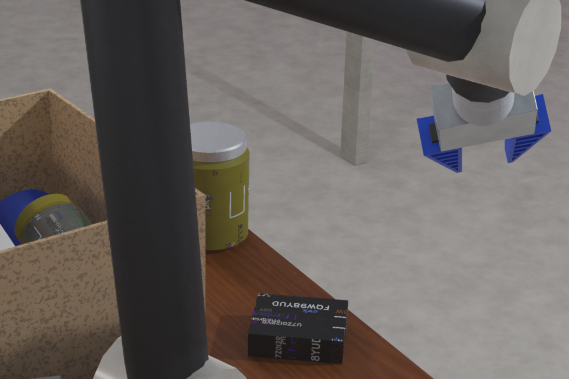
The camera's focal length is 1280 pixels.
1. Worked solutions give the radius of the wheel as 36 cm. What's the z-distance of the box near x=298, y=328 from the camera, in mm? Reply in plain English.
Relative to the camera, the box near x=298, y=328 sits at a depth of 1210 millimeters.
